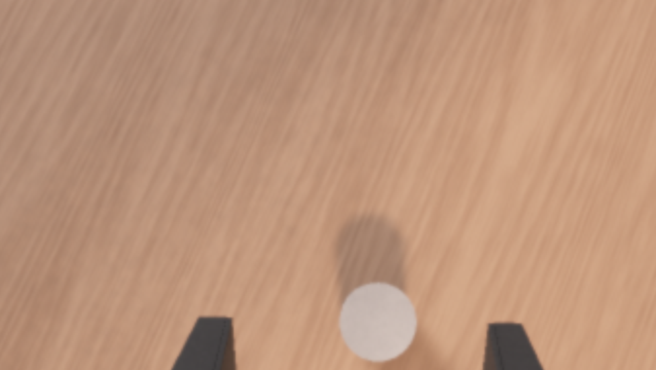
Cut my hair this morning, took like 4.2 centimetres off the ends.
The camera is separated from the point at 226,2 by 39.8 centimetres.
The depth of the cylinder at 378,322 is 31.9 centimetres.
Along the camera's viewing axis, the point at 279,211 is 38.4 centimetres out.
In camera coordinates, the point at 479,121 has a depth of 38.7 centimetres.
